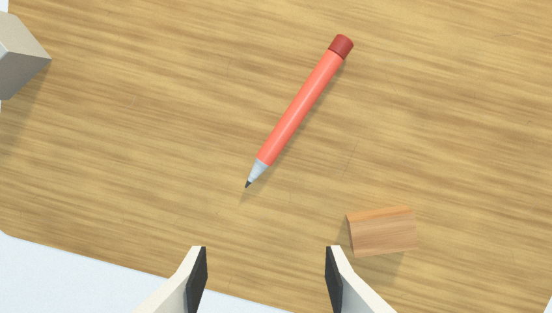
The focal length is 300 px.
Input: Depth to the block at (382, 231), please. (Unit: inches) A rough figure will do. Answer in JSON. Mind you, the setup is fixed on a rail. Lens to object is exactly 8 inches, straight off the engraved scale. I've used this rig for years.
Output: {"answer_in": 8}
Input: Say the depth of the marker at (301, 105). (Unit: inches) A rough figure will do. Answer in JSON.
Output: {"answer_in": 8}
